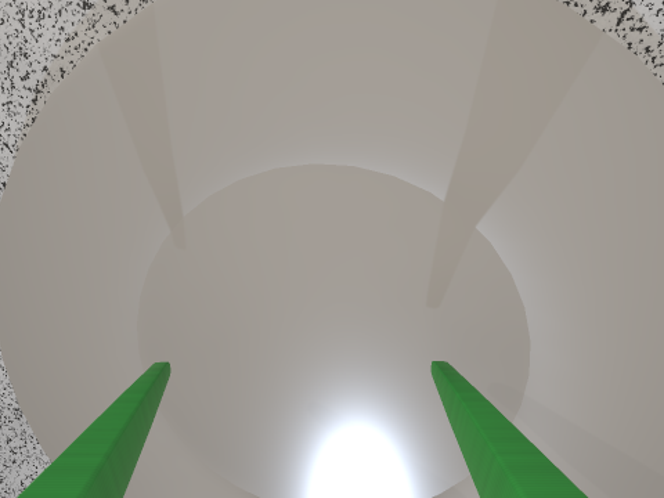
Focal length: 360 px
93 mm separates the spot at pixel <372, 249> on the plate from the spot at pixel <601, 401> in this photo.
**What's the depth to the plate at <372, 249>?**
127 mm

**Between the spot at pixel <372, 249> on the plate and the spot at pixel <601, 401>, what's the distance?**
93 mm

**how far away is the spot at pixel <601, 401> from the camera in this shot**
130 mm

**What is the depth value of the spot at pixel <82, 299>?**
133 mm

